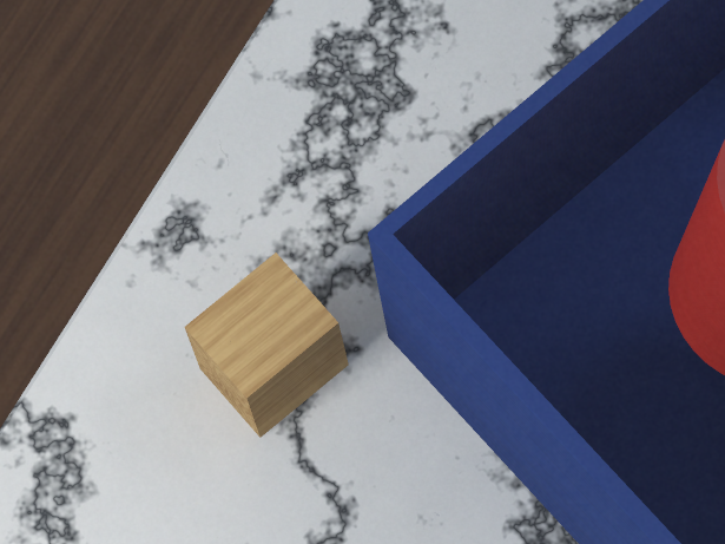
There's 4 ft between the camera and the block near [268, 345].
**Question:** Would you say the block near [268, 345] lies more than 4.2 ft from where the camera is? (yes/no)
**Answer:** no

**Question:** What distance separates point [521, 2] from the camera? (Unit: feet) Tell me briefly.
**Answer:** Point [521, 2] has a depth from the camera of 4.3 ft.

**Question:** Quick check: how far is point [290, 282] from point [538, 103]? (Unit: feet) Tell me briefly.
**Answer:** The direct distance between point [290, 282] and point [538, 103] works out to 0.4 ft.

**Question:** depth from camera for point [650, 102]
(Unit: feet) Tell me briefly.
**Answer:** The depth of point [650, 102] is 4.1 ft.

